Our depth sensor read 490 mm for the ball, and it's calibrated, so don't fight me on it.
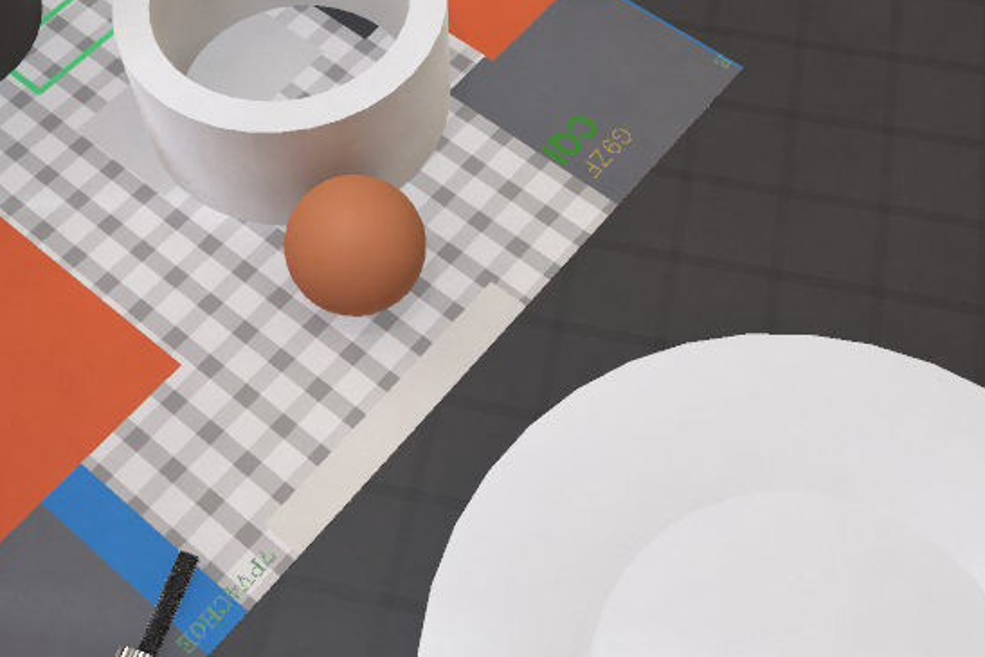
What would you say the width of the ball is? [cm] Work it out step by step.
Distance = 49.0 cm, as given
Opposite edges: (292, 214), (416, 276)
Size in the image = sqrt((416 - 292)^2 + (276 - 214)^2) = 139 px
Focal length: about 1400 px
Physical size = distance * size in the image / focal length = 49.0 * 139 / 1400 = 4.9 cm
